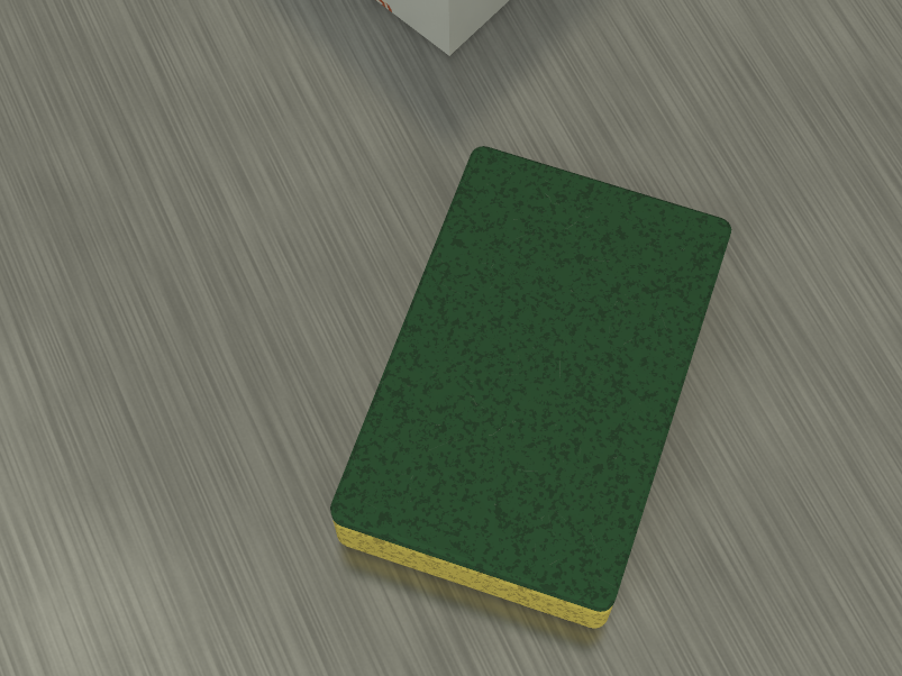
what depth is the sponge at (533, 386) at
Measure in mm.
373 millimetres.
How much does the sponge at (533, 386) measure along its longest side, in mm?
117 millimetres.
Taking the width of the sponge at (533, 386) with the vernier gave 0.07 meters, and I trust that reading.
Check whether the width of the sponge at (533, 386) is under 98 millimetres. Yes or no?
Yes
